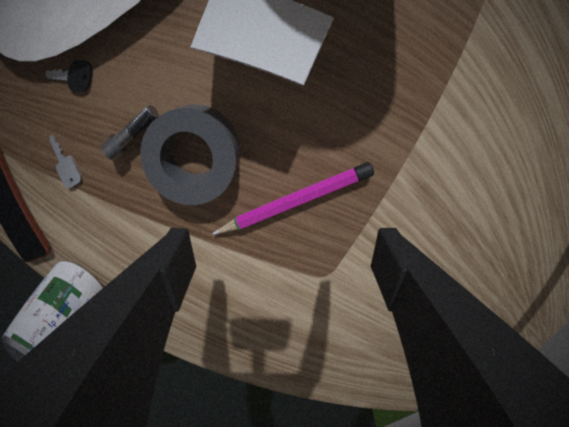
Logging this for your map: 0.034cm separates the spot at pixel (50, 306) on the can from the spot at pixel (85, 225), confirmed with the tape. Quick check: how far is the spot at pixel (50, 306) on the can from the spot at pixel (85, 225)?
It looks closer to 7.9cm, so I'd double-check that 0.034cm.
